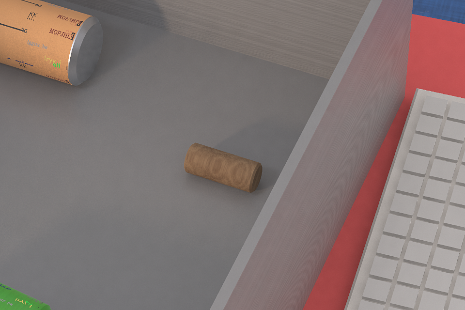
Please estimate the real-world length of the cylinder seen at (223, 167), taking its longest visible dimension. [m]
0.05 meters

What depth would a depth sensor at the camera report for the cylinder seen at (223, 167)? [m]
1.26 meters

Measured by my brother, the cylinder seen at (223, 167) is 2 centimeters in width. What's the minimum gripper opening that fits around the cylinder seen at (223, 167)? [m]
0.02 meters

